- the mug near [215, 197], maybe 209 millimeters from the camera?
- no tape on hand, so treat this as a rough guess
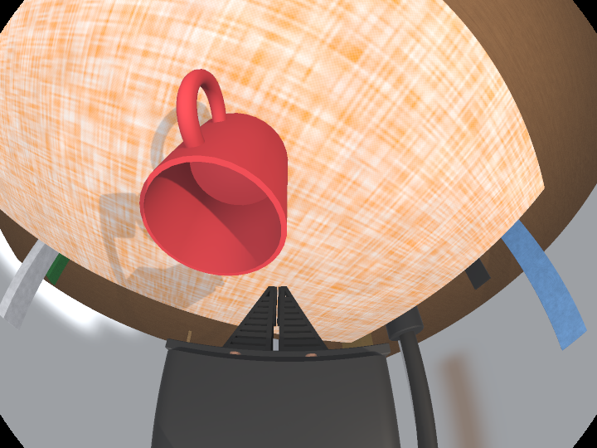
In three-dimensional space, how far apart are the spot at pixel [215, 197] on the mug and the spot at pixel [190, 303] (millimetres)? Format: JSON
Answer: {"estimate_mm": 239}
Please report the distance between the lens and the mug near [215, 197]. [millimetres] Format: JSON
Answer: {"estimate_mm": 188}
